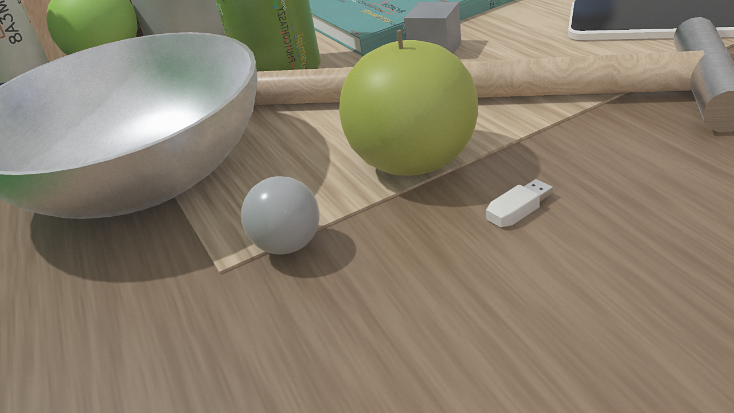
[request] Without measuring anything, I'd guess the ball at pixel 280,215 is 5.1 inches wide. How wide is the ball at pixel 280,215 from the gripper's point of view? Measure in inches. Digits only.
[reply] 1.5
